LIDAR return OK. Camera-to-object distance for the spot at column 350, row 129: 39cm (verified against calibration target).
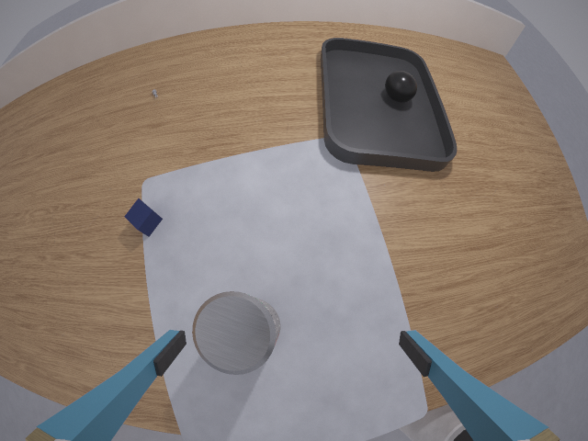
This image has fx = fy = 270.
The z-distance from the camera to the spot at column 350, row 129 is 39cm.
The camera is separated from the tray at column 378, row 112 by 40.5cm.
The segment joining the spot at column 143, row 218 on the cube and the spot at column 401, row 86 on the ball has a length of 42.7cm.
